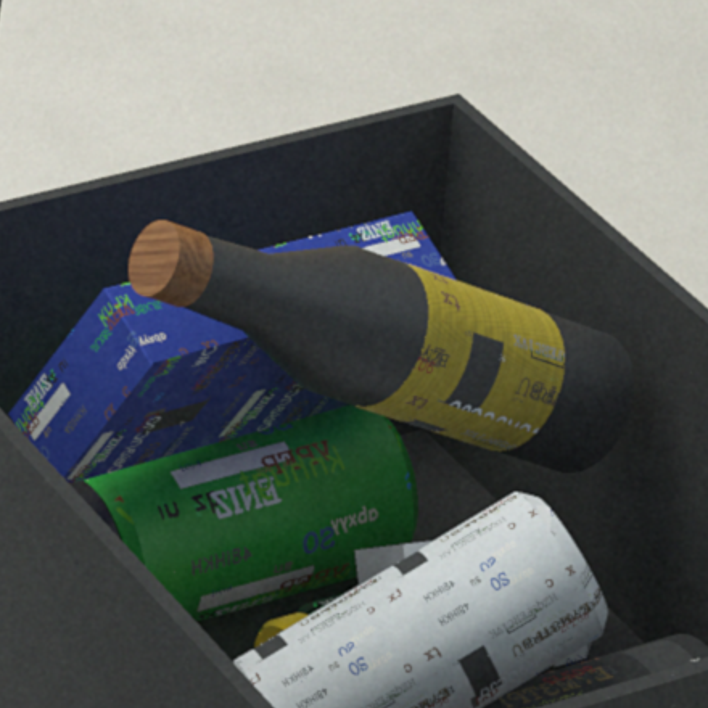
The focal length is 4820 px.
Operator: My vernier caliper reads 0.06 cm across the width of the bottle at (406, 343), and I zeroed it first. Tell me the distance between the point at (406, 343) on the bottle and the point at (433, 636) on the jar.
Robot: approx 0.12 m
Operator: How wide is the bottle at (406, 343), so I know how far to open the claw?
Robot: I think there's been a mix-up: it looks like 0.06 m, not 0.06 cm.
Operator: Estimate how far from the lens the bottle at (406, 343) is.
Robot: Roughly 1.88 m.
